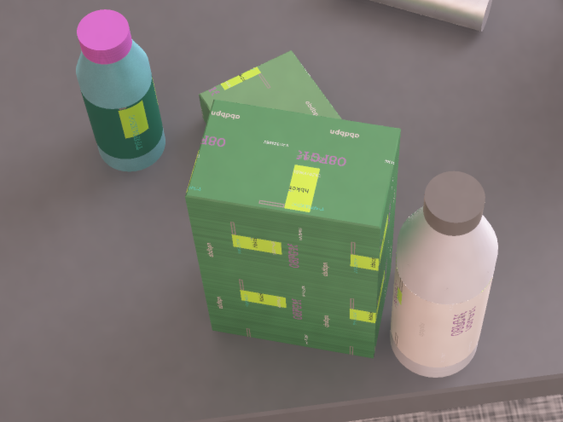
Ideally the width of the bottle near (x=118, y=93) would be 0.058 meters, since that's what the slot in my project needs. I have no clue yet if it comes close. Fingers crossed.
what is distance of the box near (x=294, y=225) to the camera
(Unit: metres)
0.644
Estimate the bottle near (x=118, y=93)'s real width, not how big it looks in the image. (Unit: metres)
0.043
